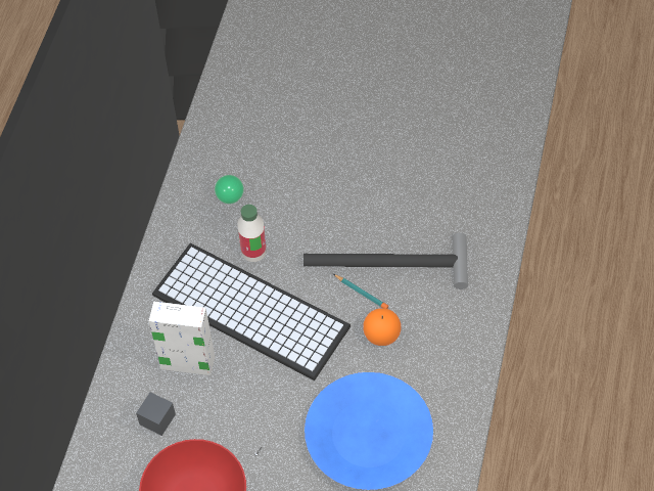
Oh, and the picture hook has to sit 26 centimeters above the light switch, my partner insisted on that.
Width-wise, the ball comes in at 6 centimeters.
